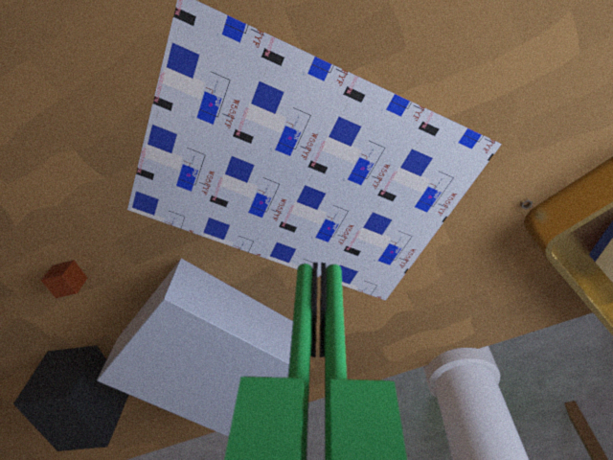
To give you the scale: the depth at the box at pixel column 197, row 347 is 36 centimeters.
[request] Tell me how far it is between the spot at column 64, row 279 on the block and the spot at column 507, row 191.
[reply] 36.6 centimeters.
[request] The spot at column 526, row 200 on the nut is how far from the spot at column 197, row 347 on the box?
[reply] 29 centimeters.
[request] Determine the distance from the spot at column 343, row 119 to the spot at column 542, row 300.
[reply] 25.5 centimeters.
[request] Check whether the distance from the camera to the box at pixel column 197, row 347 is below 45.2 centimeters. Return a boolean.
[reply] True
